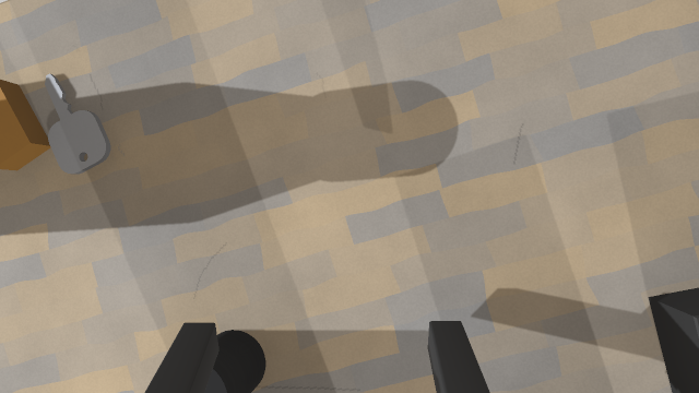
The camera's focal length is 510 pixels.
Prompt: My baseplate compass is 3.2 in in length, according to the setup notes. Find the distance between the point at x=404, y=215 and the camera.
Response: 7.8 in.

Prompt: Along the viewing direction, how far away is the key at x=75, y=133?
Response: 8.5 in.

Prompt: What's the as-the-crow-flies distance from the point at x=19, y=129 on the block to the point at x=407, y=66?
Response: 6.2 in.

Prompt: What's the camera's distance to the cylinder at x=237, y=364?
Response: 7.1 in.

